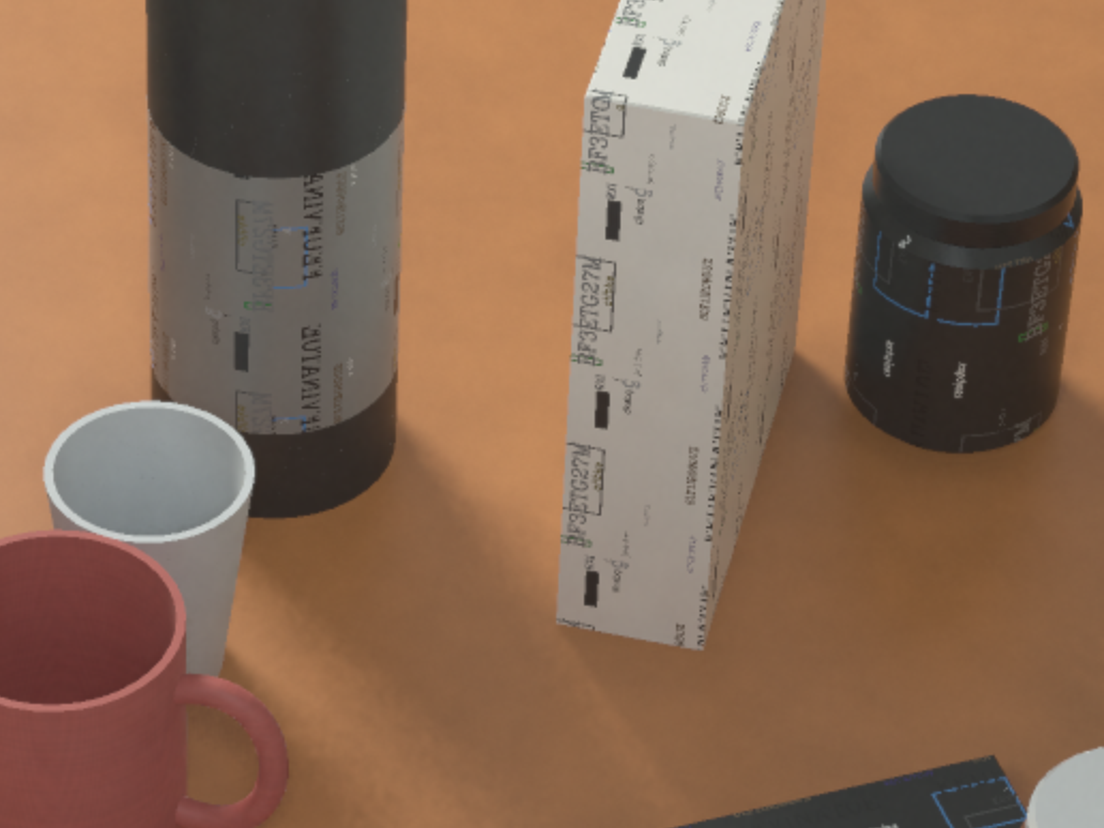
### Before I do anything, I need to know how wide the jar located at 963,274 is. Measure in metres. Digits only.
0.08

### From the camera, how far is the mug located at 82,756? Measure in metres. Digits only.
1.74

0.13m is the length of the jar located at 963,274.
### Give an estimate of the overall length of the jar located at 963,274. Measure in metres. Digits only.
0.13

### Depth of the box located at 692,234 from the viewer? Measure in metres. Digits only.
1.81

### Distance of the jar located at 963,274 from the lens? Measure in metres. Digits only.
1.95

